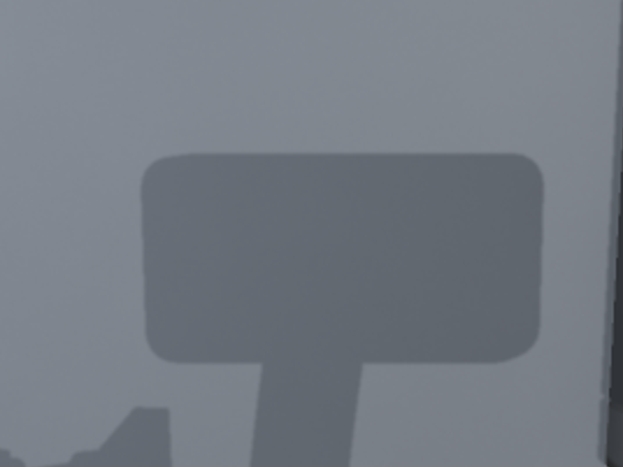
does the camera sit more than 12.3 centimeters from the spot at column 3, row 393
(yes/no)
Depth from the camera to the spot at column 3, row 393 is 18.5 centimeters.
yes
